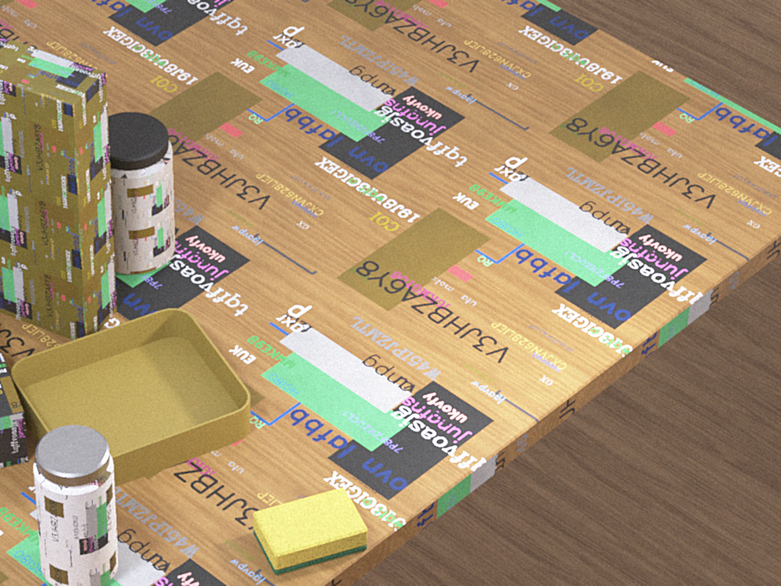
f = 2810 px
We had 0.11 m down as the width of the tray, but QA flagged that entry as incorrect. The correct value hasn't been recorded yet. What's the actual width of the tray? The tray: about 0.19 m.
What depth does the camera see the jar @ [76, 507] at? About 2.33 m.
